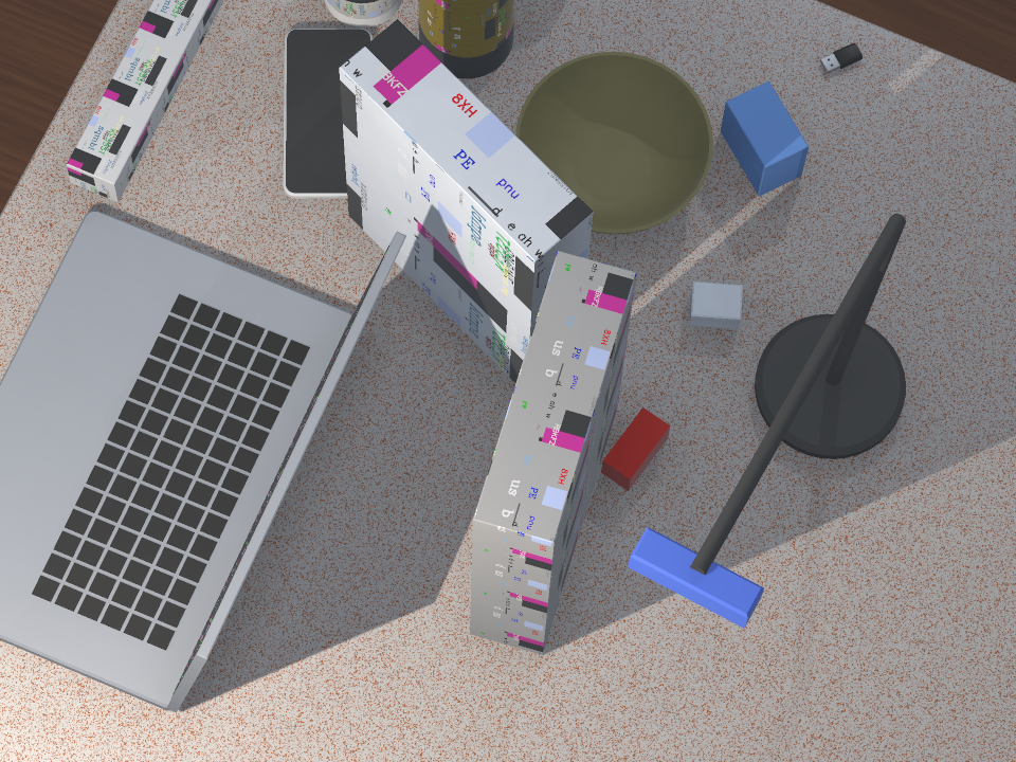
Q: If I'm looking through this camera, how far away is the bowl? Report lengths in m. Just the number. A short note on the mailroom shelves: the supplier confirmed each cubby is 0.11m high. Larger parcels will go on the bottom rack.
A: 2.76
